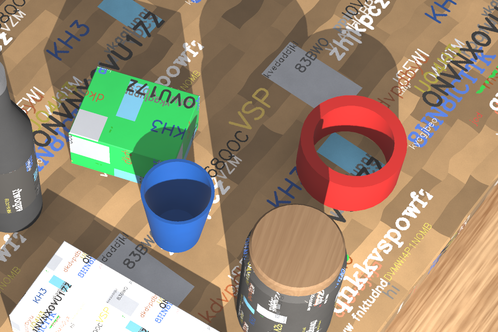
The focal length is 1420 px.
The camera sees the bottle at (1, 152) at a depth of 1.2m.
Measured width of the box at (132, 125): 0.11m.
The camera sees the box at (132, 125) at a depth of 1.3m.
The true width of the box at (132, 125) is 0.11m.
